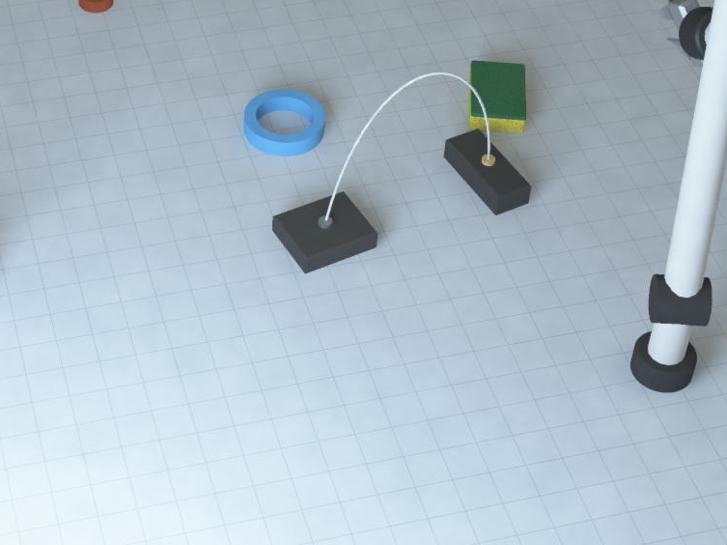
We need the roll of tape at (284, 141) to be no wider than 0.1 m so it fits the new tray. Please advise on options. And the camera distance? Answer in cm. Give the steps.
Real size ≈ 10.4 cm
Endpoints: (245, 120), (324, 125)
Size in the image = √((324 - 245)² + (125 - 120)²) = 79 px
Focal length ≈ 1810 px
Depth = focal length · real size / size in the image = 1810 · 10.4 / 79 = 238.3 cm
